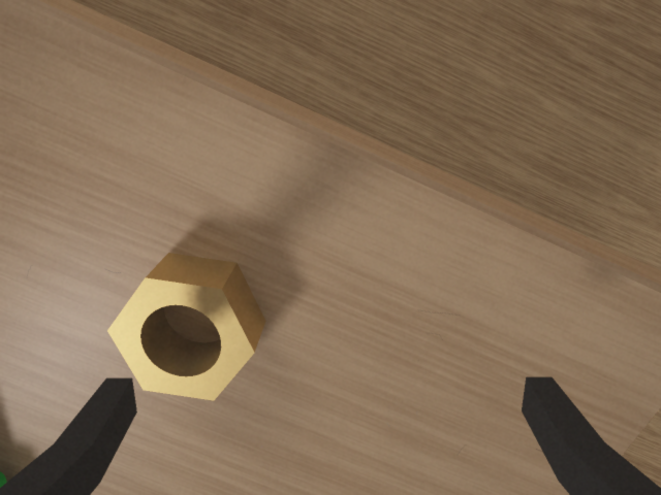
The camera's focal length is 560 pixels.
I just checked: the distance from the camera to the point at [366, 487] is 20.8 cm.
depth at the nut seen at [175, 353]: 18.1 cm
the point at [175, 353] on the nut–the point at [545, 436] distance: 11.2 cm
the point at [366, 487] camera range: 20.8 cm
